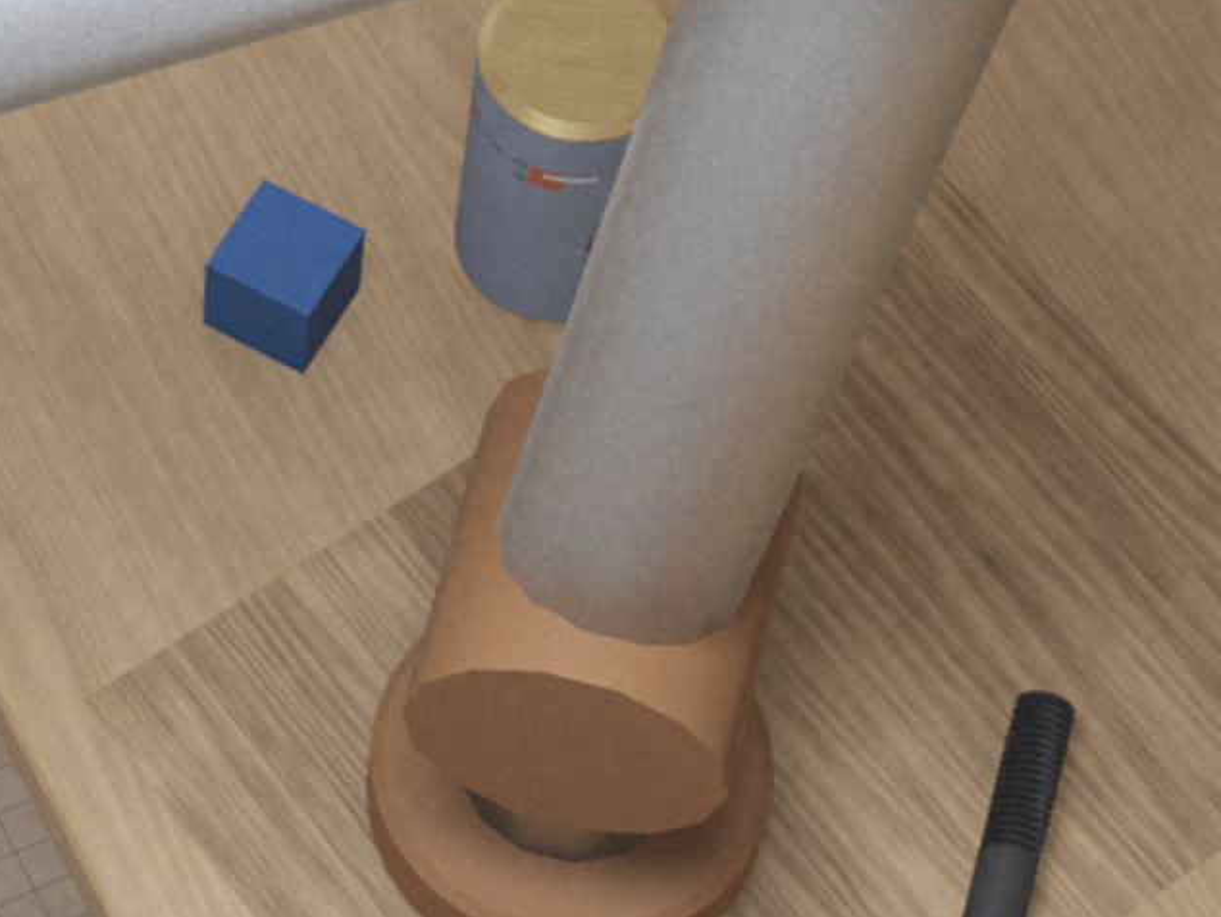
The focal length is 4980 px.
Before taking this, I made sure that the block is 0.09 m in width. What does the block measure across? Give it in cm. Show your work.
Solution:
Actual size = 9.0 cm (your figure)
So the width is 9.0 cm.
